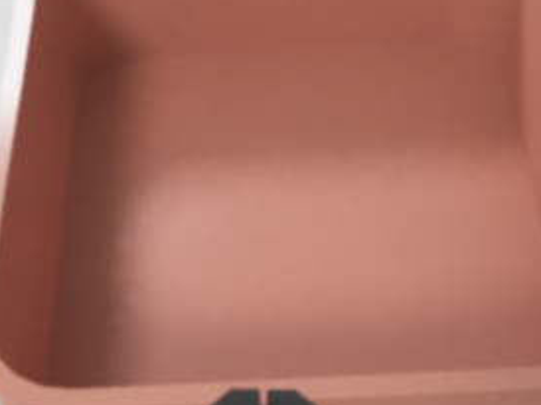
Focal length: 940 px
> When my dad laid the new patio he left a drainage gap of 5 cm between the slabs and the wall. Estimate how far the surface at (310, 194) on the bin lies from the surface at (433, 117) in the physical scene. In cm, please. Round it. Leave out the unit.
7
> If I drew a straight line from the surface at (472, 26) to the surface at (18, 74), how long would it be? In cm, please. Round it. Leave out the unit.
23
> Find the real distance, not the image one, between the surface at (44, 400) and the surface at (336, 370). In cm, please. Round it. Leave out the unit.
13
